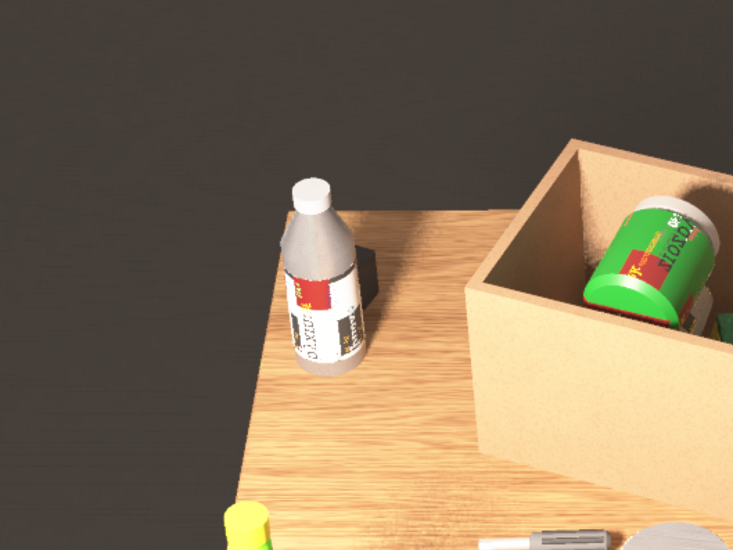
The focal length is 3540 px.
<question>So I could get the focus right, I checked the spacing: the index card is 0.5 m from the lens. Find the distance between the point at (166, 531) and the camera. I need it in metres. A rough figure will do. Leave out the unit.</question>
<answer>3.8</answer>
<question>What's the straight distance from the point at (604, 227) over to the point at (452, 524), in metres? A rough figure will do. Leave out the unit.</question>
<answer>0.3</answer>
